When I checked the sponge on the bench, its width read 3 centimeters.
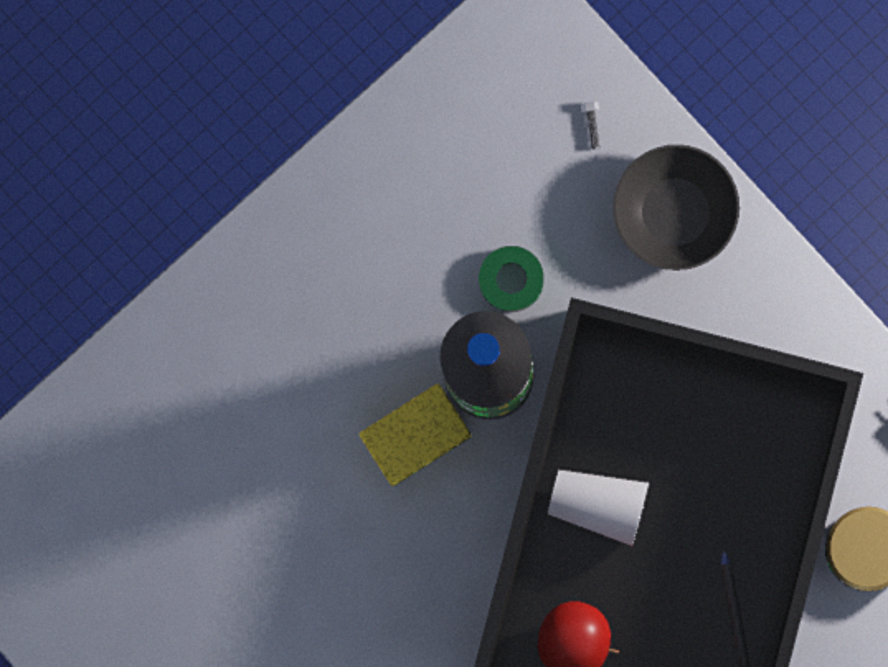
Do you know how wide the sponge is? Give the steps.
Actual size ≈ 3.0 cm (from the question)
So the width is 3.0 cm.
